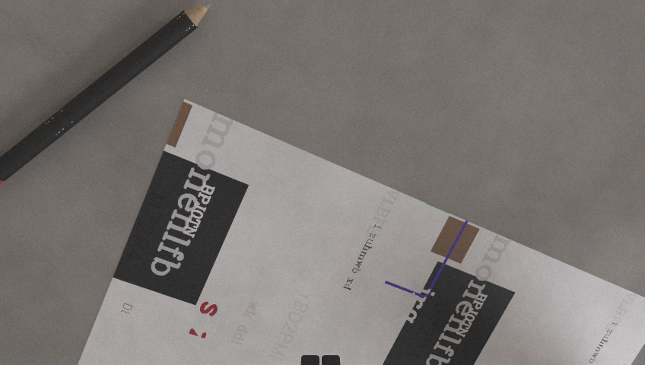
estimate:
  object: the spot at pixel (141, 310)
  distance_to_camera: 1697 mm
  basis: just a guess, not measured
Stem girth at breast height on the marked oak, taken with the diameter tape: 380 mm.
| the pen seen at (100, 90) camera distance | 215 mm |
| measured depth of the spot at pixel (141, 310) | 253 mm |
